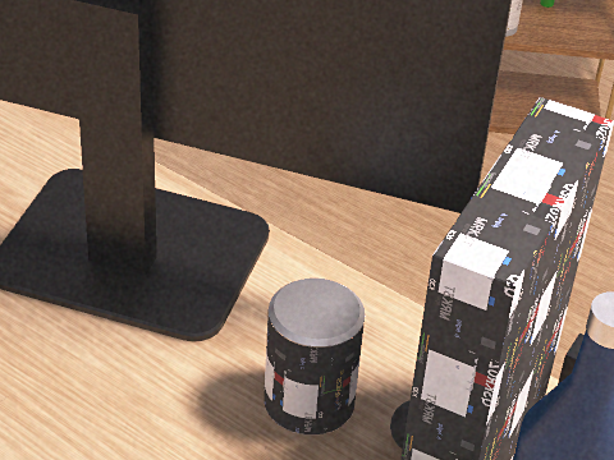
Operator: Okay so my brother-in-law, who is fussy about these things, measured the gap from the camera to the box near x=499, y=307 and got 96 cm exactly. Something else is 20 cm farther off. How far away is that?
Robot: 116 cm
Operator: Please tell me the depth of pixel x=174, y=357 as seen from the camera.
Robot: 132 cm
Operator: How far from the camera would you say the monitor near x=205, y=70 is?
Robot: 124 cm
